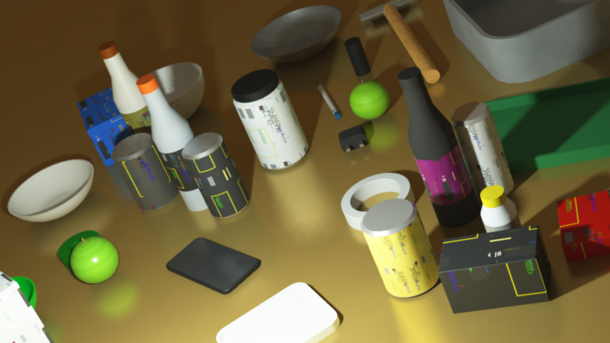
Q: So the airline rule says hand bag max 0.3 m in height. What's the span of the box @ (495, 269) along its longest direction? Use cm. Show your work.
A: Distance ≈ 141.7 cm
Endpoints: (440, 278), (549, 262)
Apparent size = √((549 - 440)² + (278 - 262)²) = 110 px
Focal length ≈ 1180 px
True size = distance · apparent size / focal length = 141.7 · 110 / 1180 = 13.2 cm
